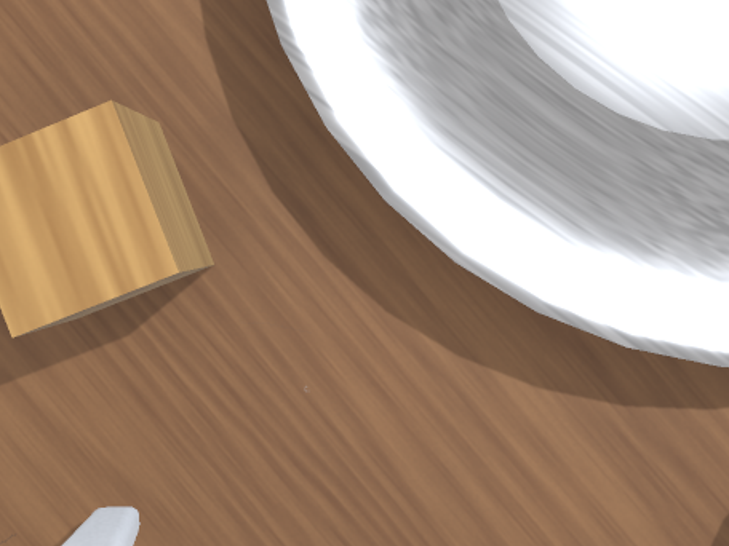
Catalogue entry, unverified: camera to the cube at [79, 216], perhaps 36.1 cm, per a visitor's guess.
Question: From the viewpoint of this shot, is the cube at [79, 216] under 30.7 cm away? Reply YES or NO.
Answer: YES

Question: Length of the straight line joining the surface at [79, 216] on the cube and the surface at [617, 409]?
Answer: about 9.9 cm

